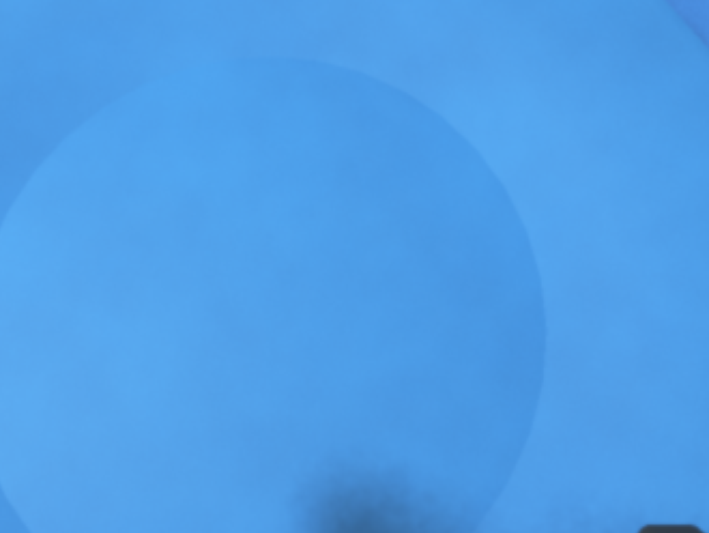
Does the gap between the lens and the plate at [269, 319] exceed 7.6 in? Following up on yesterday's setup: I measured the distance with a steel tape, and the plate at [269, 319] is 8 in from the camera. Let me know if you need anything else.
yes

